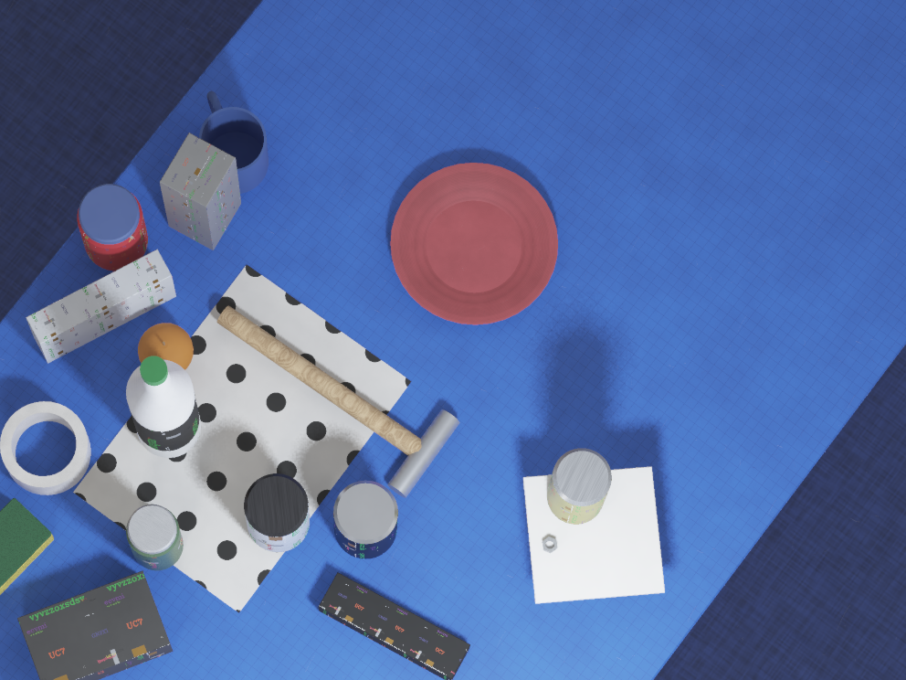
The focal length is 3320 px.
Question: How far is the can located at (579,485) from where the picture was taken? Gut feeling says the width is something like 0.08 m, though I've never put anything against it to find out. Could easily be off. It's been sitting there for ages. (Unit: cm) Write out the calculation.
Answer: Physical span ≈ 6.4 cm
Edges: (551, 476), (605, 496)
Span in pixels = √((605 - 551)² + (496 - 476)²) = 58 px
Depth = focal length · physical span / span in pixels = 3320 · 6.4 / 58 = 366.3 cm
